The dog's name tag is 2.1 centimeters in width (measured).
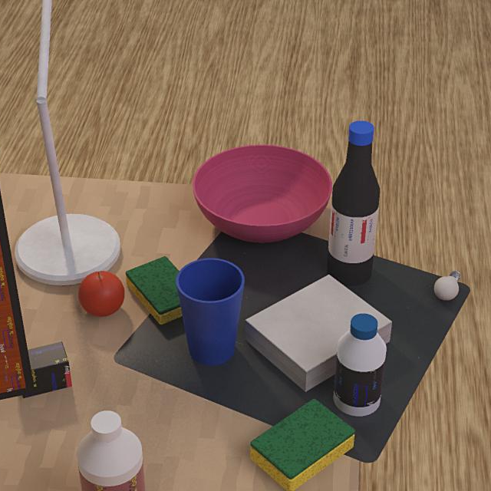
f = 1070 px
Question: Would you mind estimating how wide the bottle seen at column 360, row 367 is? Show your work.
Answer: Depth ≈ 121.4 cm
Edge pixels: (336, 362), (383, 367)
Size in pixels = sqrt((383 - 336)^2 + (367 - 362)^2) = 47 px
Physical size = depth * size in pixels / focal length = 121.4 * 47 / 1070 = 5.3 cm
